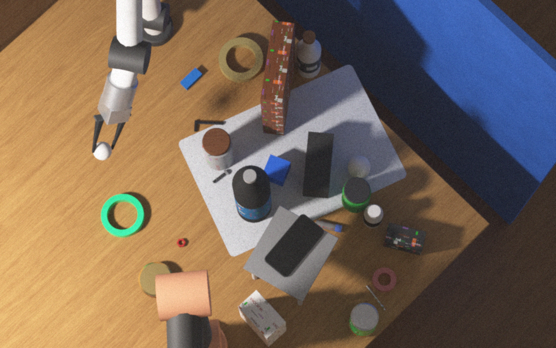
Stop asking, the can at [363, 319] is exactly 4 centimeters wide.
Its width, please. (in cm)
4 centimeters
